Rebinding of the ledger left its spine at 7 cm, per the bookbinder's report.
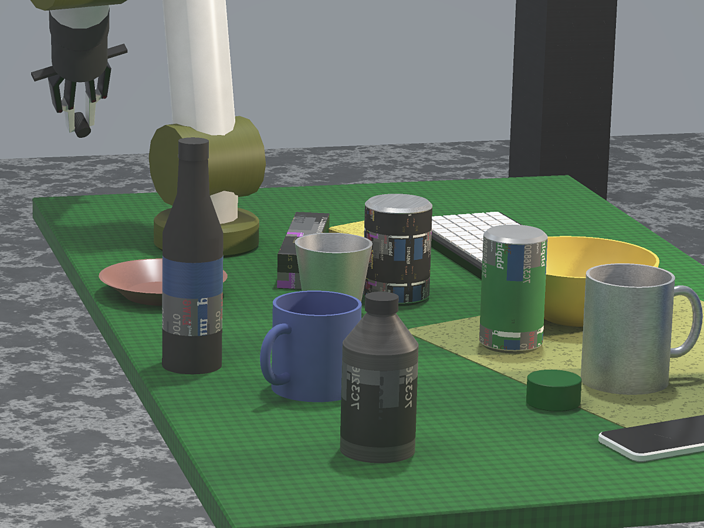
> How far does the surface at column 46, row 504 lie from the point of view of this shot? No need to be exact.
444 cm.
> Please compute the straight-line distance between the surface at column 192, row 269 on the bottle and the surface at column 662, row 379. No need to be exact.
47 cm.
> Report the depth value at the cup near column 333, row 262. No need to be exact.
263 cm.
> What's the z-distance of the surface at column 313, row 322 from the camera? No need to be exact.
237 cm.
